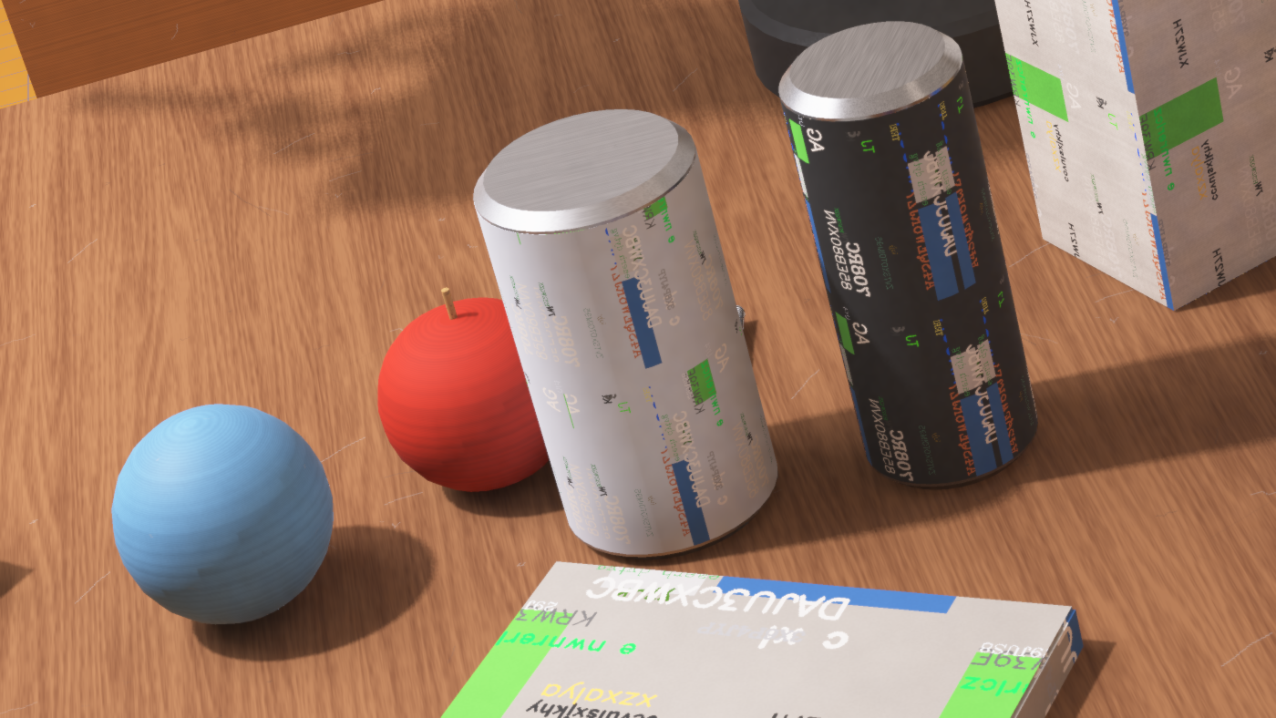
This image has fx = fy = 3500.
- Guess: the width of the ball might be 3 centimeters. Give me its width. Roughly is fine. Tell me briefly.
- The span of the ball from edge to edge is 7 centimeters.
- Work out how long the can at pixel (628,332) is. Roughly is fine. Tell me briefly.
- The longest visible dimension of the can at pixel (628,332) is 13 centimeters.
